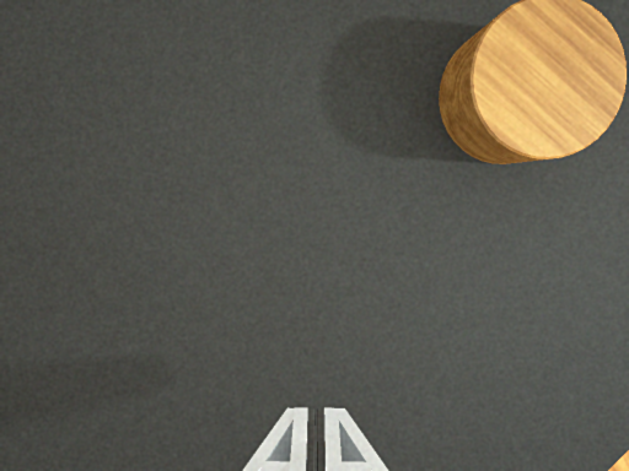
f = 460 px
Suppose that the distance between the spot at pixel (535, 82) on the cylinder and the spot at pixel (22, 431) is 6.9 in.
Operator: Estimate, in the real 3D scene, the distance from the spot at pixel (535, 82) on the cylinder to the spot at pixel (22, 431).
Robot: 6.9 in.
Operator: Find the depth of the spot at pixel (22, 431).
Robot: 5.5 in.
